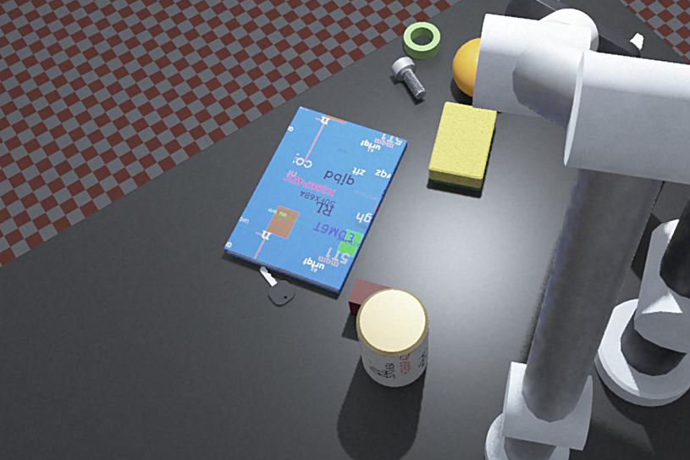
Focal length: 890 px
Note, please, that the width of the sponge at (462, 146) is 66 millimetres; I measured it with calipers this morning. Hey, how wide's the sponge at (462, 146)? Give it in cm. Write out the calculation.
Physical size ≈ 6.6 cm (given)
So the width is 6.6 cm.
